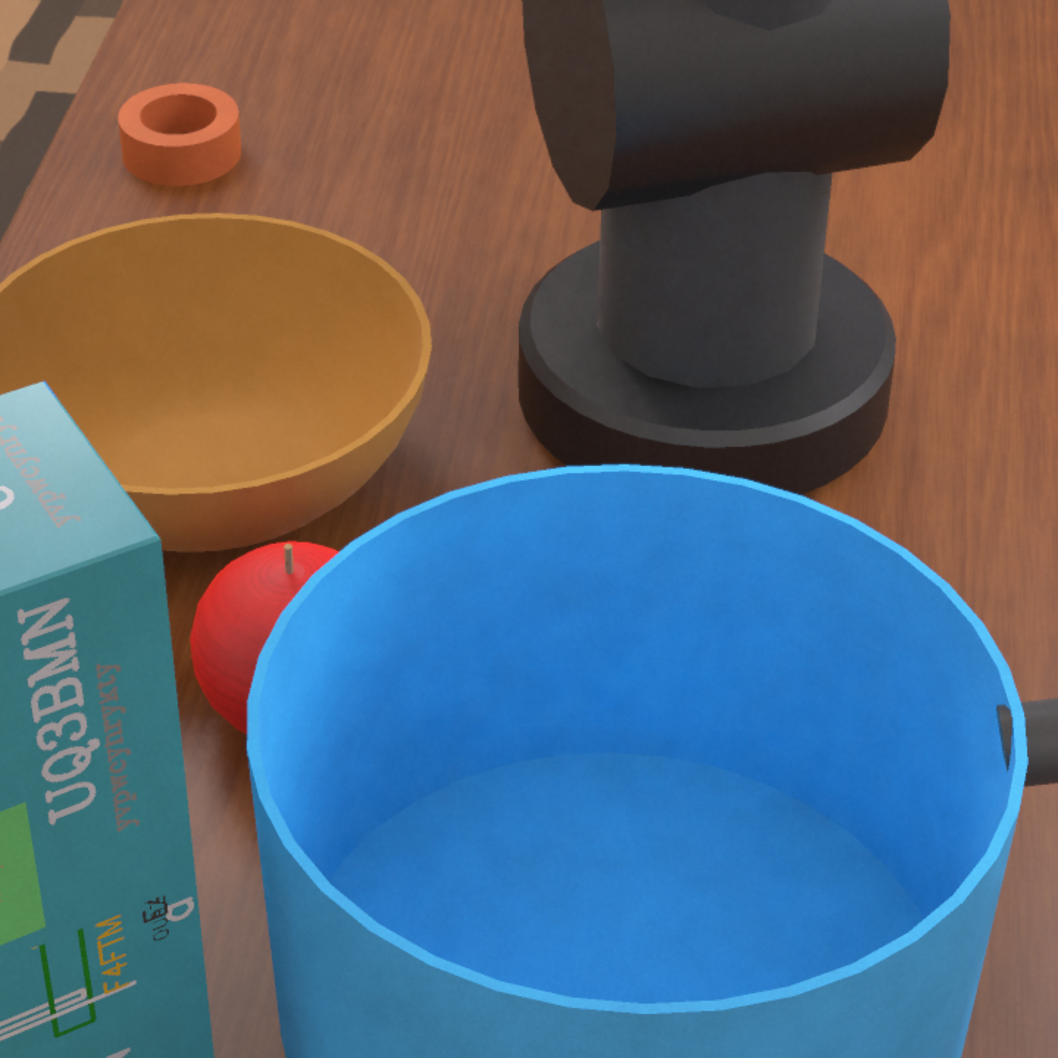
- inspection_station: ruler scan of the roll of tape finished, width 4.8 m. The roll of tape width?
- Roughly 4.8 cm. The 4.8 m figure must have the wrong number or unit.
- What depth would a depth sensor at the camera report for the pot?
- 80.4 cm
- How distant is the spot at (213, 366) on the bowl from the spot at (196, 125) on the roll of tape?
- 18 cm
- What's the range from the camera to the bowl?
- 95.7 cm
